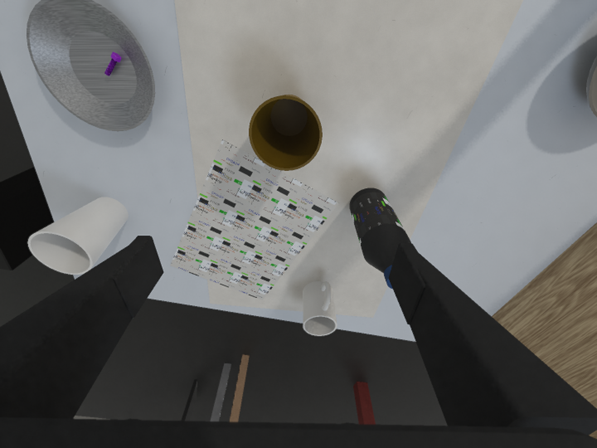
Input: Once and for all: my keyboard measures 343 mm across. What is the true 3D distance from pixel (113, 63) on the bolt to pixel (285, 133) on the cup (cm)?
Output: 22.6 cm
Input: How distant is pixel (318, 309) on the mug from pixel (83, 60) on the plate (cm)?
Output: 50.7 cm
